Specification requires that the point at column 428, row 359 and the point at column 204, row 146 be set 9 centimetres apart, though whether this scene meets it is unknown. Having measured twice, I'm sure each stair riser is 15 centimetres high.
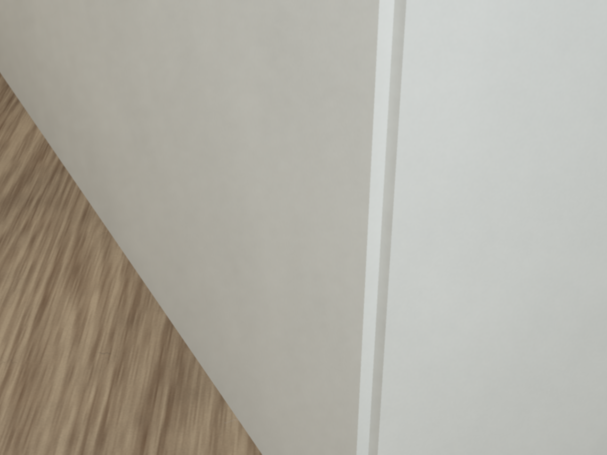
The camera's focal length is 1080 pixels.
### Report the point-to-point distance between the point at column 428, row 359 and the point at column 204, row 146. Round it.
roughly 10 centimetres

